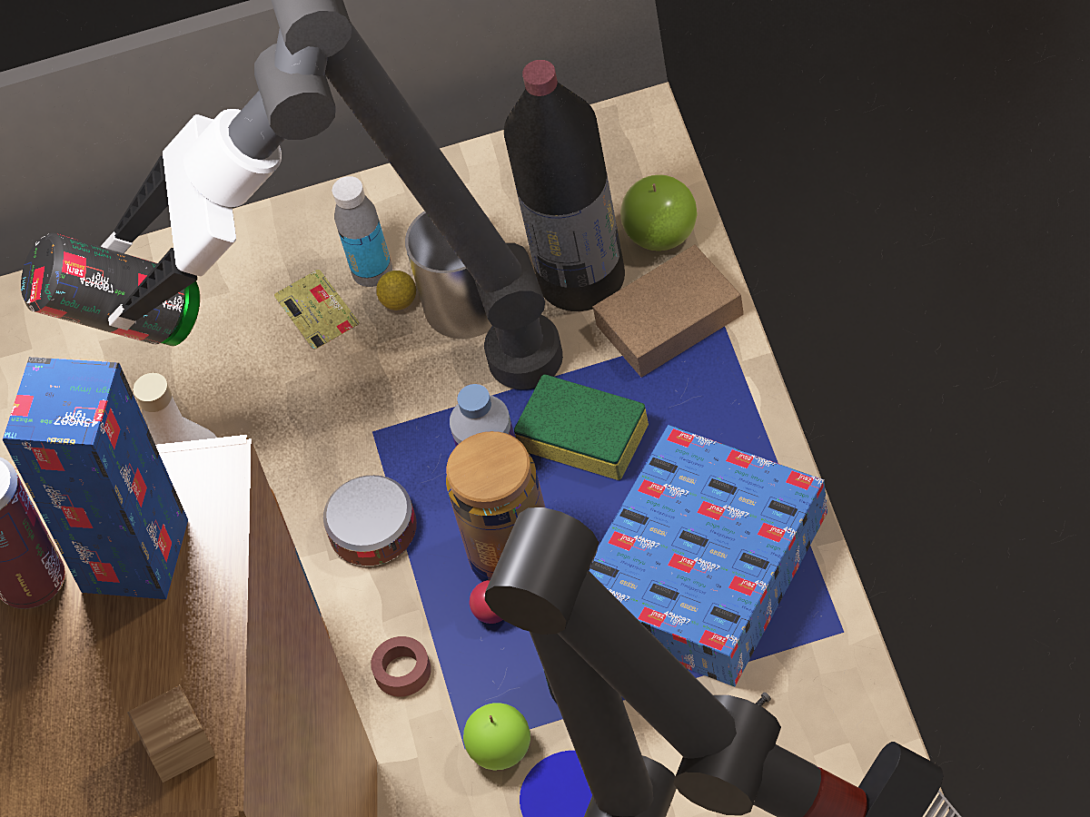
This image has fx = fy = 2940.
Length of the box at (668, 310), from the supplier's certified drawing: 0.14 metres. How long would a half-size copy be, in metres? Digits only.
0.07
